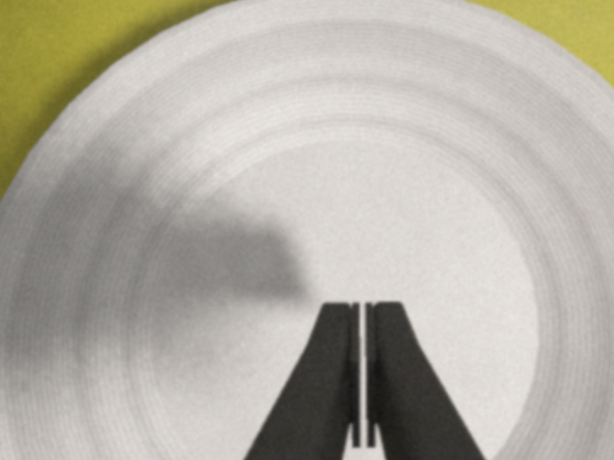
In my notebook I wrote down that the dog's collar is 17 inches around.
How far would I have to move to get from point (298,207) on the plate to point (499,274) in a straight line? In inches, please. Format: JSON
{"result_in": 2.8}
